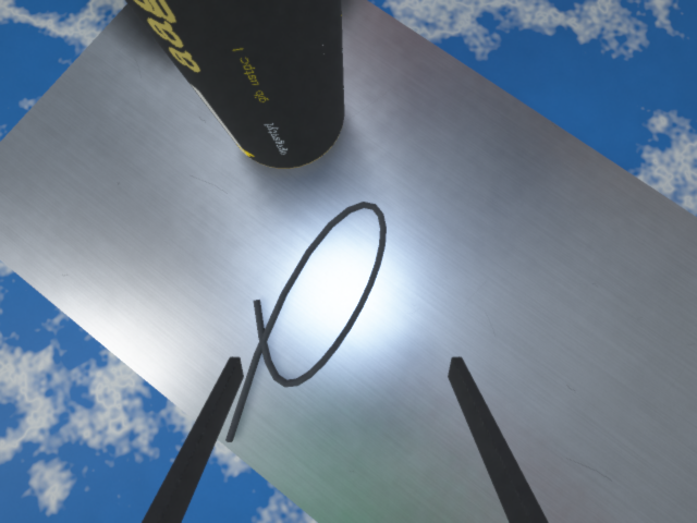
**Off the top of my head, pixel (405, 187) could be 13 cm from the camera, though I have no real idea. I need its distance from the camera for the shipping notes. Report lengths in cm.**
15.7 cm

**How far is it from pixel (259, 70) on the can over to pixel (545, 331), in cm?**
17.4 cm

